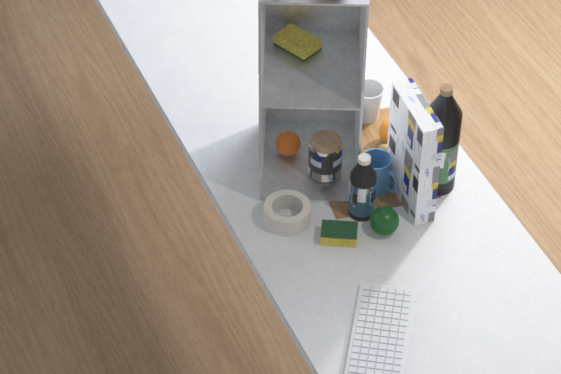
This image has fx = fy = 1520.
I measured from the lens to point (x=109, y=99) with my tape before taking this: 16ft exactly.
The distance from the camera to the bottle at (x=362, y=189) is 12ft.
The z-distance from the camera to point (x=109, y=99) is 16ft.
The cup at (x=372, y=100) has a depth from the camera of 13ft.
